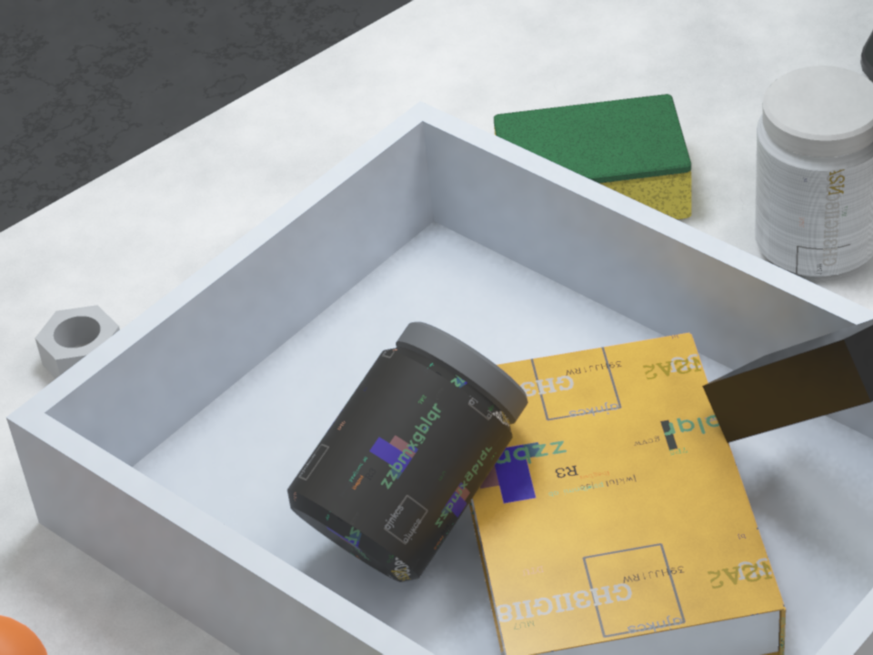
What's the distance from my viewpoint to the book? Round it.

103 cm.

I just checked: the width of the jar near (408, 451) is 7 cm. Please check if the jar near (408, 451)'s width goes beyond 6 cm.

Yes.

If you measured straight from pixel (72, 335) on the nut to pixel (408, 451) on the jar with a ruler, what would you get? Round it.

26 cm.

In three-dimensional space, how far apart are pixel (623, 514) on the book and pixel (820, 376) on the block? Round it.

11 cm.

